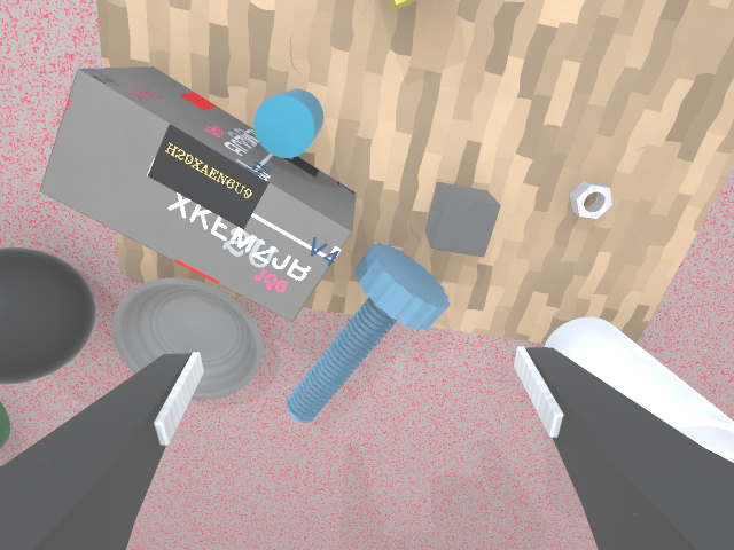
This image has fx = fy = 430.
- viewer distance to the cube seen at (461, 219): 0.199 m
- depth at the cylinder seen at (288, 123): 0.168 m
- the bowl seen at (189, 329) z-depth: 0.252 m
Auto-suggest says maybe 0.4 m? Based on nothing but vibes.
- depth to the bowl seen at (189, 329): 0.252 m
